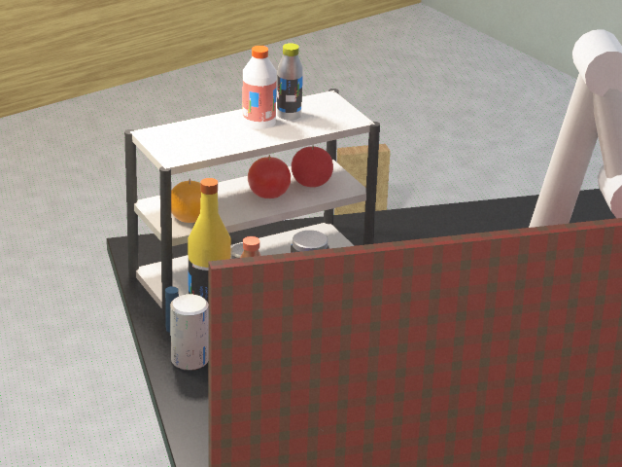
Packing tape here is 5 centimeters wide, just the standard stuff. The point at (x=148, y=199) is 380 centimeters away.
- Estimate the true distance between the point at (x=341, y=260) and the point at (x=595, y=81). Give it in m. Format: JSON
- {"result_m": 0.8}
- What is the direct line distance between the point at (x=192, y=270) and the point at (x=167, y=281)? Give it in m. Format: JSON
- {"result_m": 0.11}
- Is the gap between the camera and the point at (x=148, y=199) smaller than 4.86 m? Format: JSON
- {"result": true}
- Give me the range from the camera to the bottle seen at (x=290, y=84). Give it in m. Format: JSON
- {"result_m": 3.73}
